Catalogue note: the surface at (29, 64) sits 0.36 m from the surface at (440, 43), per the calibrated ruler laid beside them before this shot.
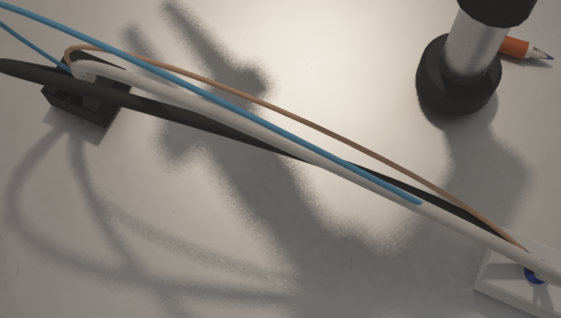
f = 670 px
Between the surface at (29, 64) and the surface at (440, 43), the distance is 0.36 m.
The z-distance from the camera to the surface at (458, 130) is 0.618 m.
